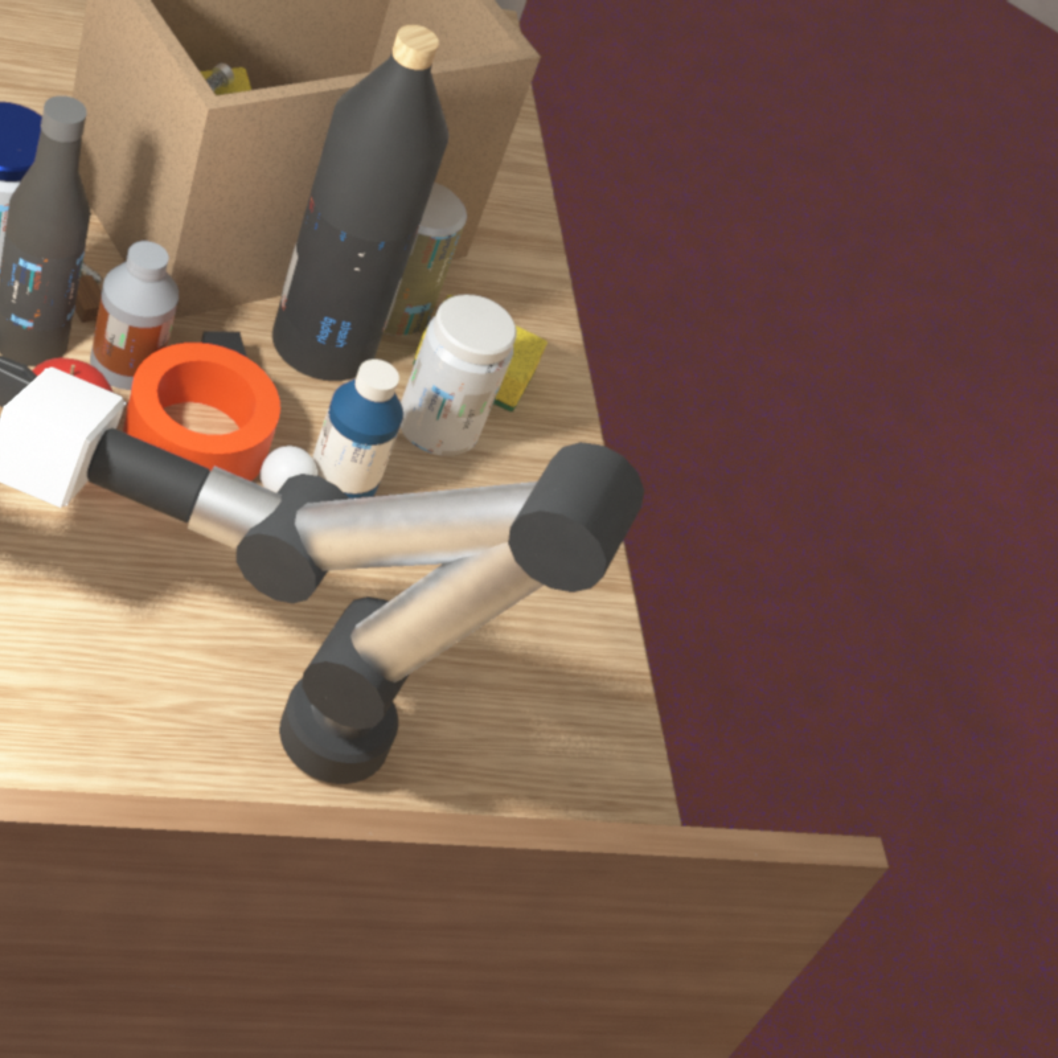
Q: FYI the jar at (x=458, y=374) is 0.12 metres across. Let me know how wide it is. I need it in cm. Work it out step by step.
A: True size = 12.0 cm, as given
So the width is 12.0 cm.
